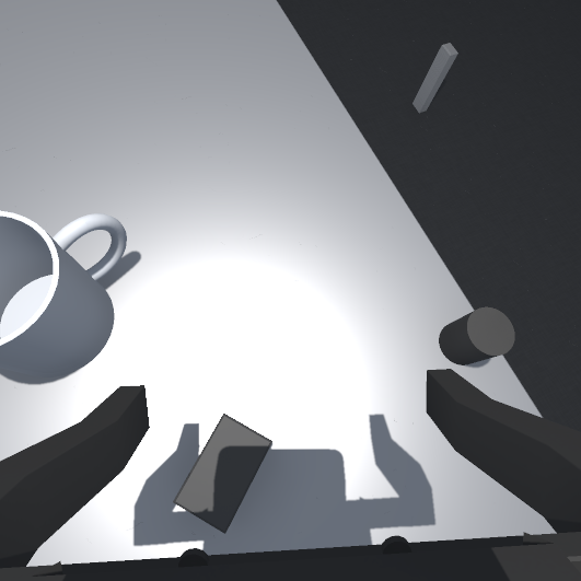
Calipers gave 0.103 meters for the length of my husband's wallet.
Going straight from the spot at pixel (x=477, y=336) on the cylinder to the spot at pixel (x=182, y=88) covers 0.332 meters.
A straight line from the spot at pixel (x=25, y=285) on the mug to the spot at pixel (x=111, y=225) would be 0.099 meters long.
